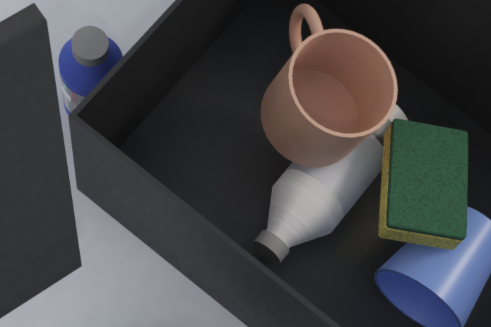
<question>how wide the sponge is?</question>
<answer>69 mm</answer>
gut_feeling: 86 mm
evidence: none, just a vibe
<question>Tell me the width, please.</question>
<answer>69 mm</answer>
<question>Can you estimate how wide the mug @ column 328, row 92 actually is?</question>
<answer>94 mm</answer>
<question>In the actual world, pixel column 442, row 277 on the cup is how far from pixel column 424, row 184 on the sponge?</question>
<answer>77 mm</answer>
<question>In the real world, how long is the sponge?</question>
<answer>104 mm</answer>
